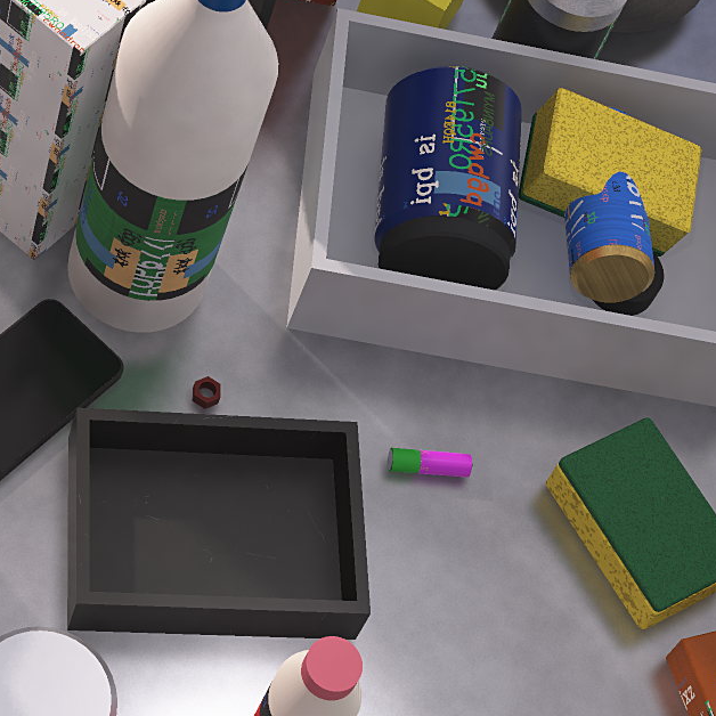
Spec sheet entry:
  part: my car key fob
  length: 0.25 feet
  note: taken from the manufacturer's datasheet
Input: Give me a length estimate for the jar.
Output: Around 0.5 feet.
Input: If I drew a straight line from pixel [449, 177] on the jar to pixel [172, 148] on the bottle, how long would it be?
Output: Around 0.8 feet.
